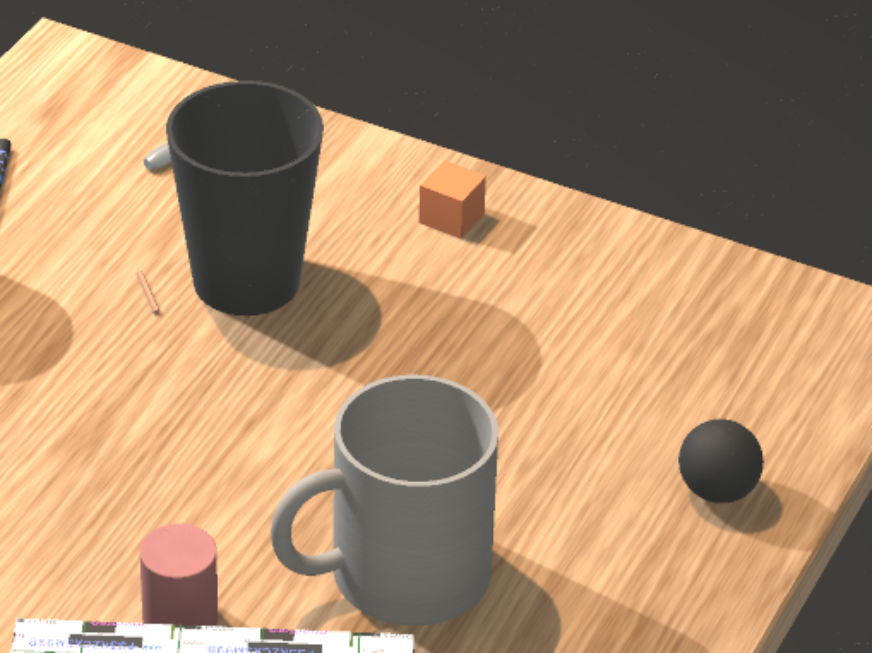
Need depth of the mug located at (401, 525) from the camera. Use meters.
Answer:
1.57 m
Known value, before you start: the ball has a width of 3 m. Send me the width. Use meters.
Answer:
Roughly 0.04 m. The 3 m figure must have the wrong number or unit.
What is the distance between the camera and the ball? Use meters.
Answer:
1.64 m
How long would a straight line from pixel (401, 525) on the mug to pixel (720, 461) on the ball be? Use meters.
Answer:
0.18 m
